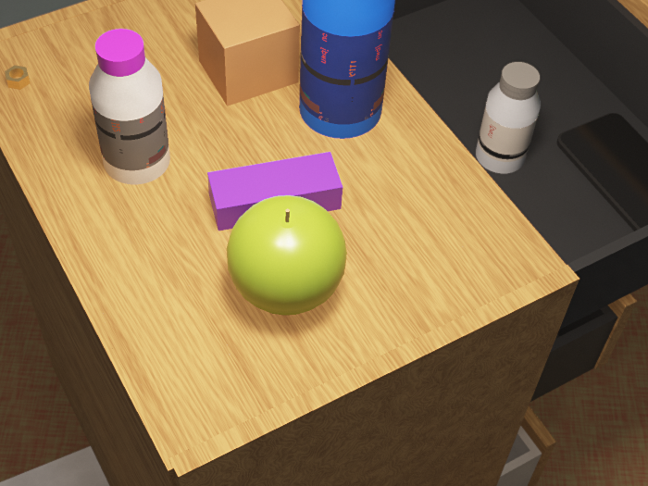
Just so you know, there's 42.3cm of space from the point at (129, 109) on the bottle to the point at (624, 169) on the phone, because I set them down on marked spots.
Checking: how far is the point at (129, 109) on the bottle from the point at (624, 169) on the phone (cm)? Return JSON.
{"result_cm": 42.3}
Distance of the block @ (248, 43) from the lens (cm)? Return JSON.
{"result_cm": 71.6}
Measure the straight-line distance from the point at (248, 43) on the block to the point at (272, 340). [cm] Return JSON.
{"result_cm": 20.9}
